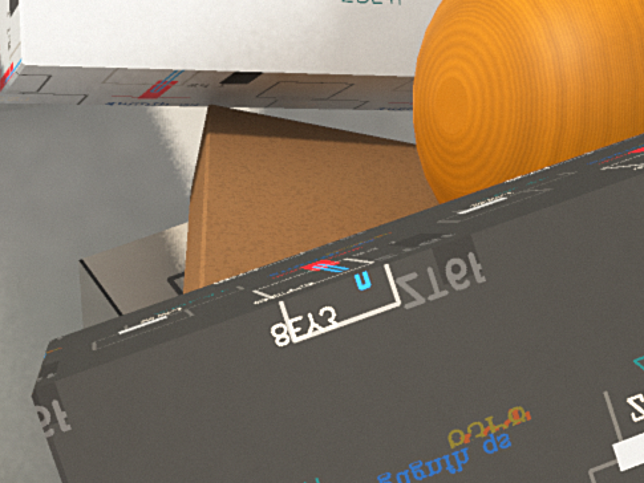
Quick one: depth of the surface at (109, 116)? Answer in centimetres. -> 44.6
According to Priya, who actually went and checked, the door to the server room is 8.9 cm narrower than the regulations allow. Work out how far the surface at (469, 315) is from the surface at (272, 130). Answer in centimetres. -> 19.5
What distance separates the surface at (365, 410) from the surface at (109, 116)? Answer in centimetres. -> 30.3
